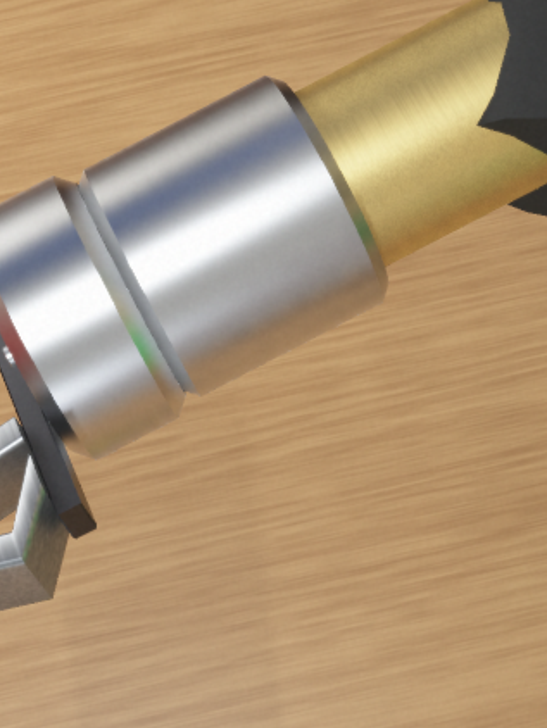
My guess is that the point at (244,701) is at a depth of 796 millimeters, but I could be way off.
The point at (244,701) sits 629 millimeters from the camera.
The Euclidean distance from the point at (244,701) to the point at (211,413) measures 103 millimeters.
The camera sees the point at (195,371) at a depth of 406 millimeters.
